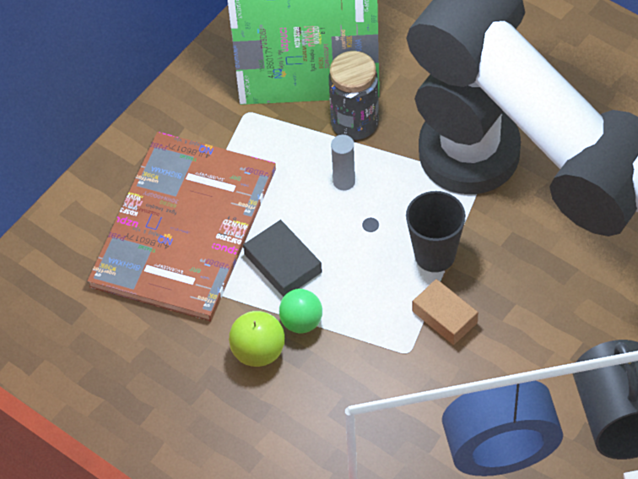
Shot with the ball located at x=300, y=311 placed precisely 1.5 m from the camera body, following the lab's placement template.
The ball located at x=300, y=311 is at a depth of 1.5 m.
